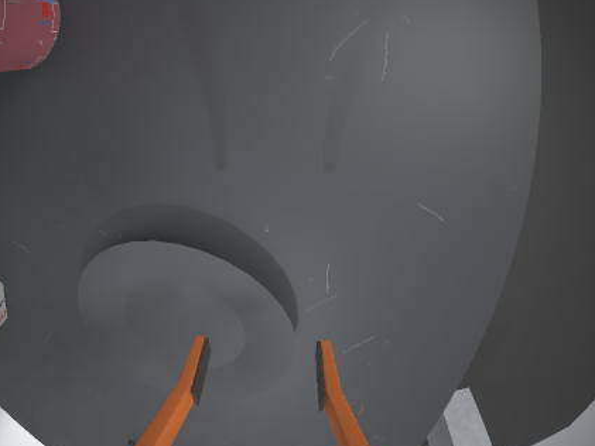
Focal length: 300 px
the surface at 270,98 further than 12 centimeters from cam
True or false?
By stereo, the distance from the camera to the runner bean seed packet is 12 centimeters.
true

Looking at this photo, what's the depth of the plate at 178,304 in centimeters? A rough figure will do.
20 centimeters

